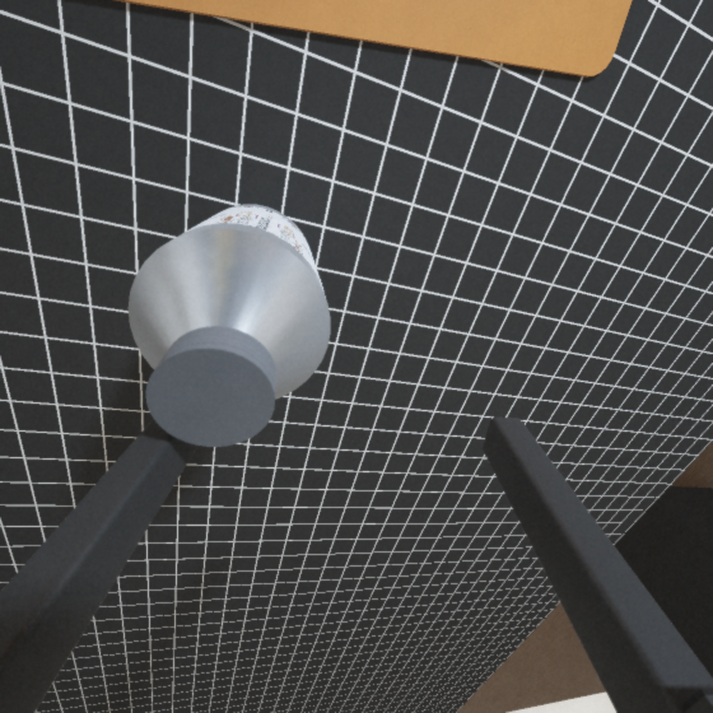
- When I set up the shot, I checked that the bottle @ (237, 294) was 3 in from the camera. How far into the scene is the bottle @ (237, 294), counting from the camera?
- Depth: 3 in.
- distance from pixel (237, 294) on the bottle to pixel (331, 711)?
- 27 in
